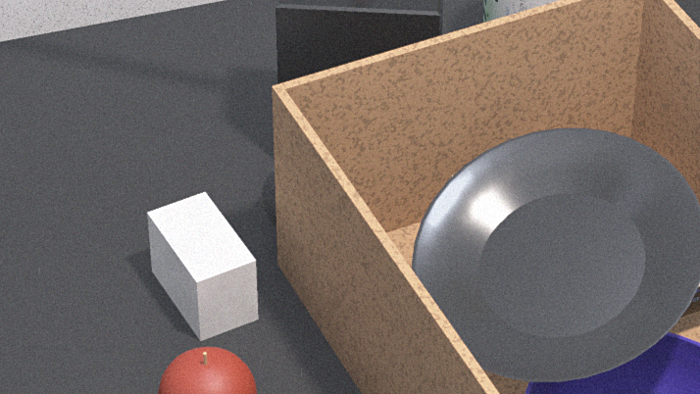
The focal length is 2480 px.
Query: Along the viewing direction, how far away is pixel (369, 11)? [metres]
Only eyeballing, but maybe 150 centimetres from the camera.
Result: 1.8
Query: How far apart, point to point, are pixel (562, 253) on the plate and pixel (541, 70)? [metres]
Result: 0.17
